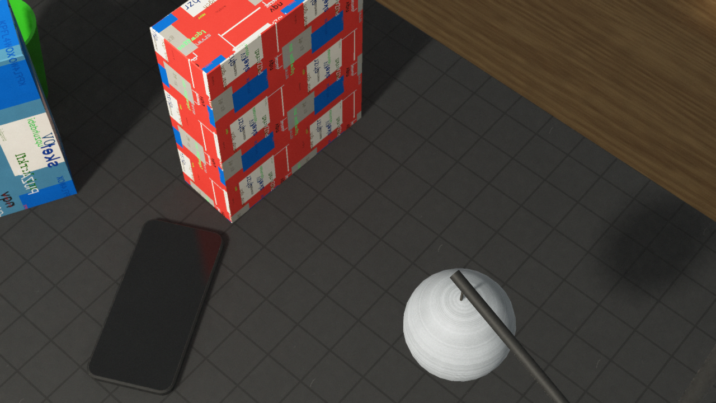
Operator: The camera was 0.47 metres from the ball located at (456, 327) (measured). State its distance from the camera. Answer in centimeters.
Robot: 47 cm
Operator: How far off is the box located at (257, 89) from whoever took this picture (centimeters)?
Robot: 64.9 cm
